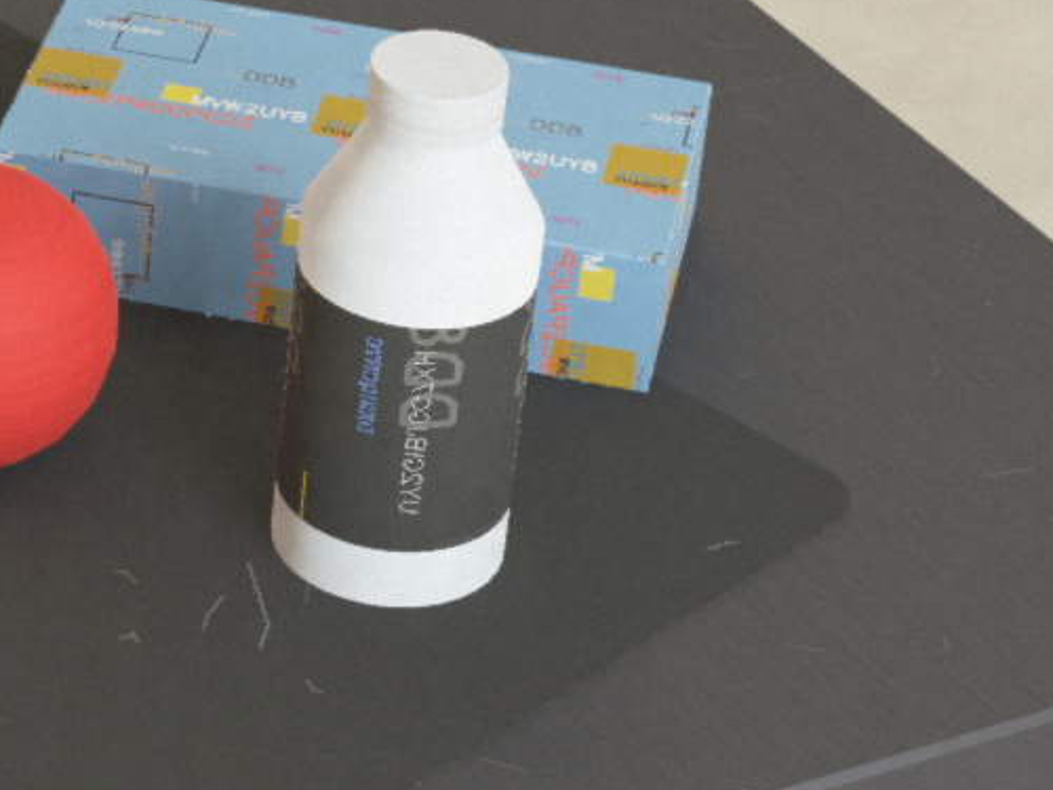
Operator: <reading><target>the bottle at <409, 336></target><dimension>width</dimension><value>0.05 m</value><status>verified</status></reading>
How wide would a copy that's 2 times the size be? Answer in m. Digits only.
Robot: 0.1
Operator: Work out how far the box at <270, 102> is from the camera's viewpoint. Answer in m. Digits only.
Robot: 1.148
